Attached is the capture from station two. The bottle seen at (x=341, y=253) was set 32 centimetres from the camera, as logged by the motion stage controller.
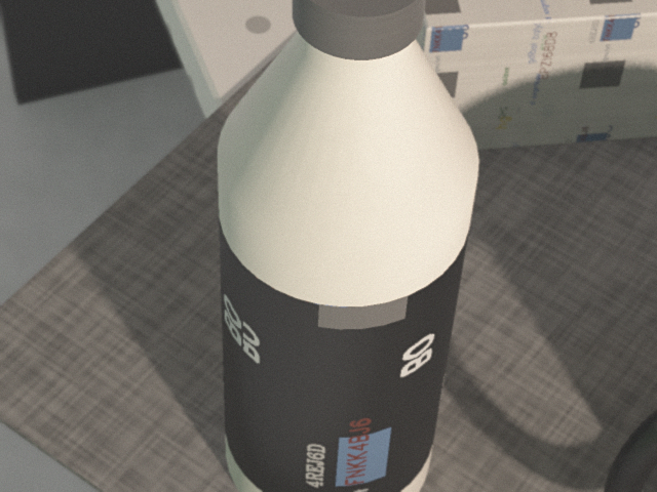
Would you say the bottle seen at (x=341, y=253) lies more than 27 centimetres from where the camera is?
yes
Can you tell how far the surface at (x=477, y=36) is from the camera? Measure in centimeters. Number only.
46
